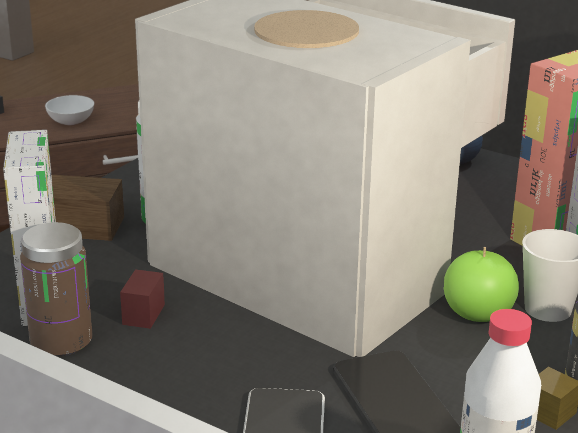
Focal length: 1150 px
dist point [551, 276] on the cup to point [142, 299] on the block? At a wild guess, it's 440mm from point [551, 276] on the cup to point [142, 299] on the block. 405mm
